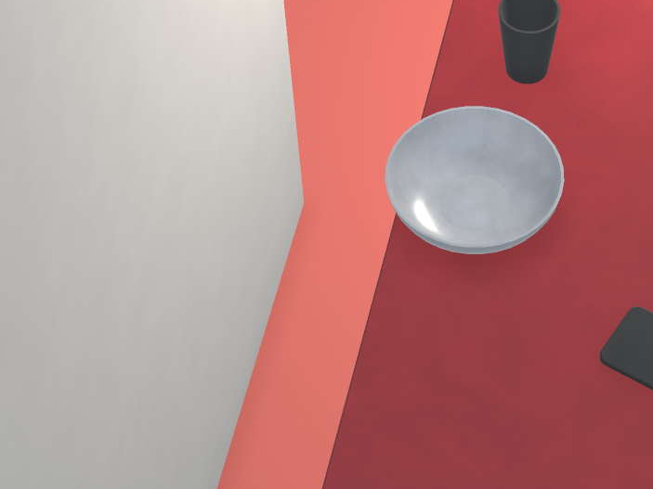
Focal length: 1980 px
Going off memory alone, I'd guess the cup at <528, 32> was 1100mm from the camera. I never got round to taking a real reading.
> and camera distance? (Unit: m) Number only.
2.07
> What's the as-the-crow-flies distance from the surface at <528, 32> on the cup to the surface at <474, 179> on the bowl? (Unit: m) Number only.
0.16
